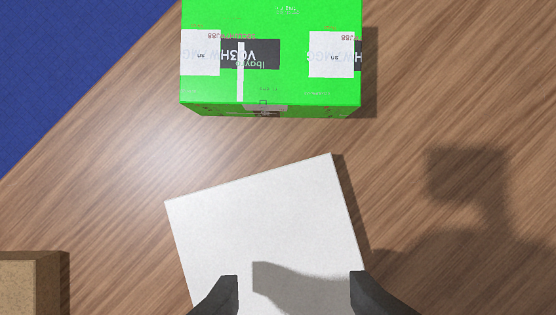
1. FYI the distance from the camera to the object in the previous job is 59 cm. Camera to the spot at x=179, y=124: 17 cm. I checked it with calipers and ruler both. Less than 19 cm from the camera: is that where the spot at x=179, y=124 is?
Yes
